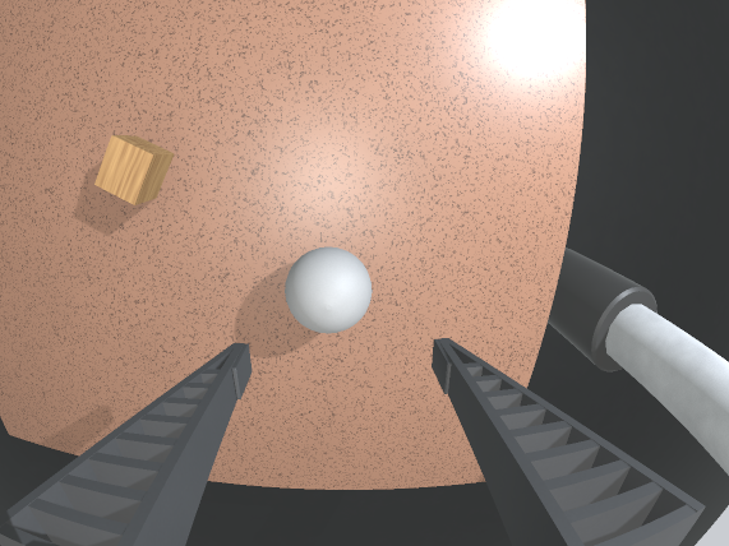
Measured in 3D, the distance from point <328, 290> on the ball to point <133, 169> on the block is 147 millimeters.
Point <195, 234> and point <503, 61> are 257 millimeters apart.
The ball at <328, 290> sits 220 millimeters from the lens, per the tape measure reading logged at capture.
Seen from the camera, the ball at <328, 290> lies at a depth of 220 millimeters.
